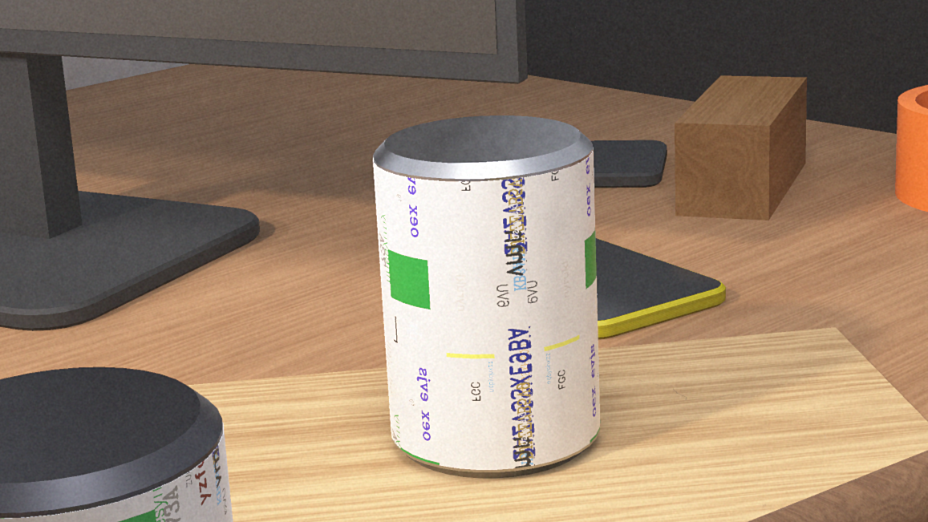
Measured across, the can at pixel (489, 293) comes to 7.2 cm.
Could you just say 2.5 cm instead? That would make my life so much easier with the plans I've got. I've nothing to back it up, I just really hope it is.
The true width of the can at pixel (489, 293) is 7.2 cm.
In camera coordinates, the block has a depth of 86.2 cm.
